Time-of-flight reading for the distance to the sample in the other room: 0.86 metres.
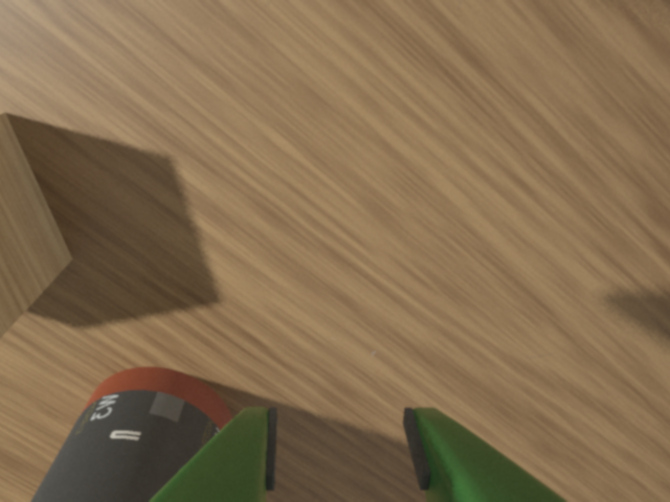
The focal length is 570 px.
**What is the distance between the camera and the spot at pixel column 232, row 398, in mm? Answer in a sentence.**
Measured from the camera, the spot at pixel column 232, row 398 is 242mm away.

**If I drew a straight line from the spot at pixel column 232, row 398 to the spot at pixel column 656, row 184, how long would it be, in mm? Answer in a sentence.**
A string stretched from the spot at pixel column 232, row 398 to the spot at pixel column 656, row 184 would measure 182mm.

